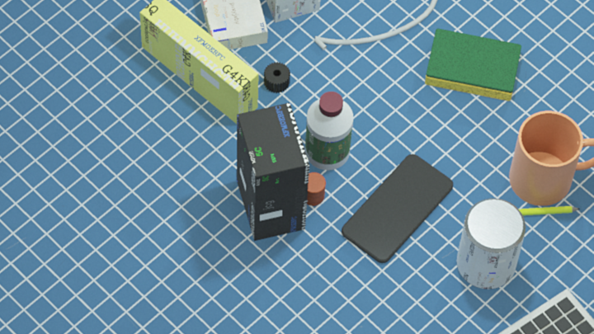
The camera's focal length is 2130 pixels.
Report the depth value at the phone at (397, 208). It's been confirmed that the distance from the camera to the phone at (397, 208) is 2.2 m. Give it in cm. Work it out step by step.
Distance ≈ 220.0 cm (your figure)
There's nothing to calculate: the depth is 220.0 cm.
